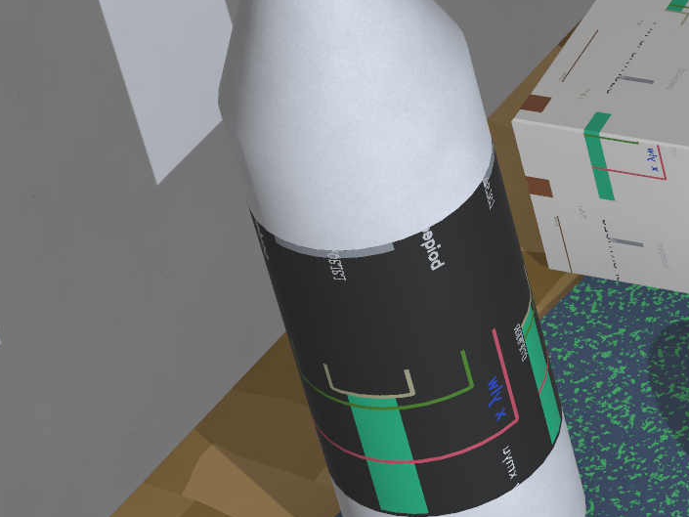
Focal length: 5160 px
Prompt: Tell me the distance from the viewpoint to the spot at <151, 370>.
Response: The distance from the camera to the spot at <151, 370> is 6.4 ft.

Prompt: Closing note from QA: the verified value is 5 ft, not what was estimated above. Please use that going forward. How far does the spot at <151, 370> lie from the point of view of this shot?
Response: The spot at <151, 370> has a depth from the camera of 5 ft.

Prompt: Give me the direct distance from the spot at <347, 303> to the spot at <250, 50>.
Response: Straight-line distance, the spot at <347, 303> to the spot at <250, 50>: 0.2 ft.

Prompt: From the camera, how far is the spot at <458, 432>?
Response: The camera is separated from the spot at <458, 432> by 4 ft.

